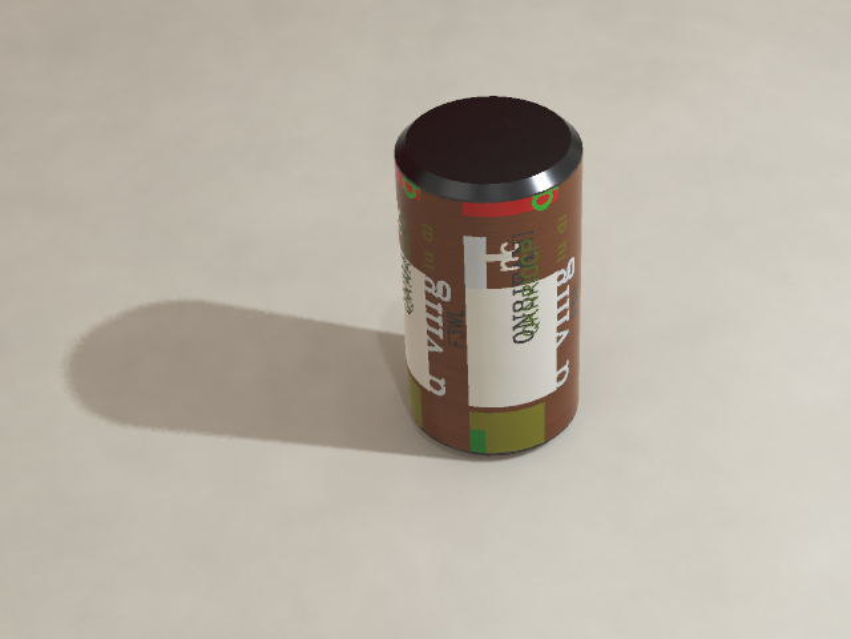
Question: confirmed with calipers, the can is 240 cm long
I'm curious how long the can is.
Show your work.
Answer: 240 cm can't be right, so I'll go by the picture.
Distance ≈ 64.2 cm
Edges: (488, 96), (488, 454)
Apparent span = 454 - 96 = 358 px
Focal length ≈ 1750 px
Actual span = distance × apparent span / focal length = 64.2 × 358 / 1750 = 13.1 cm
